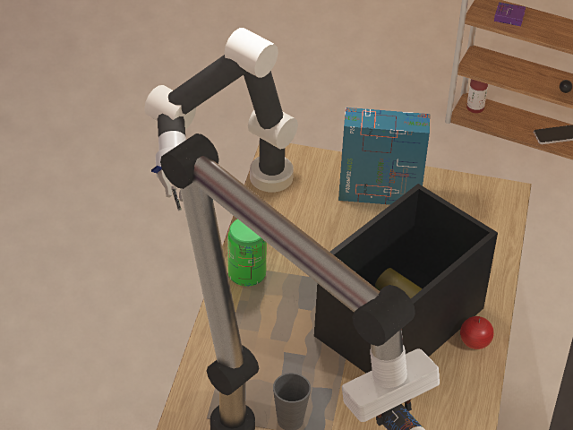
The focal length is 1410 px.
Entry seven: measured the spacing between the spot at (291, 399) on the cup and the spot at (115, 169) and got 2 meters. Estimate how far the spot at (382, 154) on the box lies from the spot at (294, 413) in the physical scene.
I get 0.66 meters.

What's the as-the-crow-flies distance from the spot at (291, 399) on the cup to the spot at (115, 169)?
You said it's 2 meters.

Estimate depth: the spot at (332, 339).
It's 2.77 meters away.

